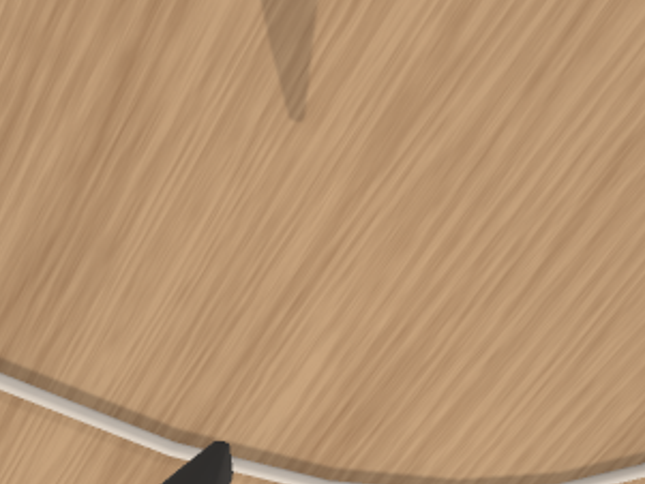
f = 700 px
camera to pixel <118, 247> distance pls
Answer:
The distance between the lens and pixel <118, 247> is 158 mm.
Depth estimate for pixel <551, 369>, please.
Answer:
Pixel <551, 369> sits 160 mm from the camera.
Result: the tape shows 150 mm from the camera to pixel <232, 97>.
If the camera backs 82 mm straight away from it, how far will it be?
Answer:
That comes to 232 mm.
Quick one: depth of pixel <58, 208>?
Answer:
Pixel <58, 208> has a depth from the camera of 160 mm.
